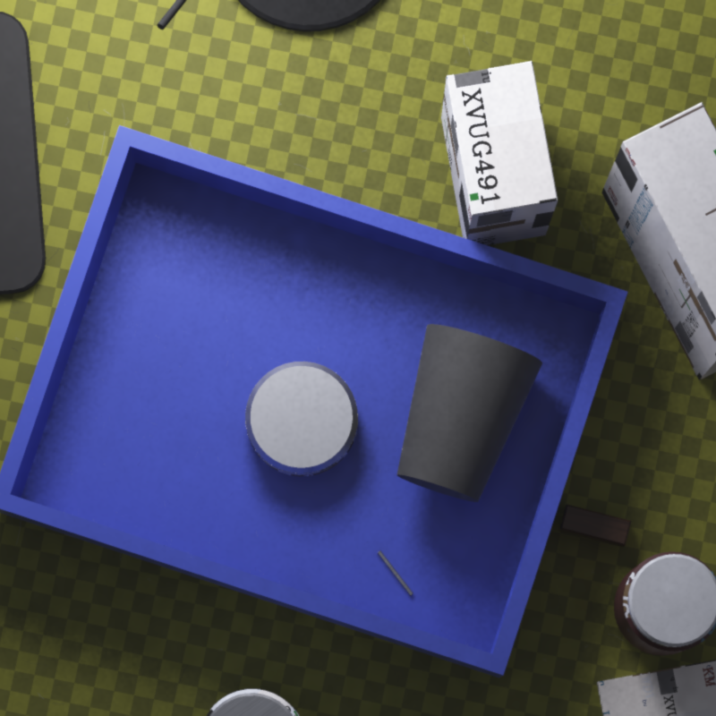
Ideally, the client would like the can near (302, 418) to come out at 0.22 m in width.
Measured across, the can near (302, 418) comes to 0.08 m.
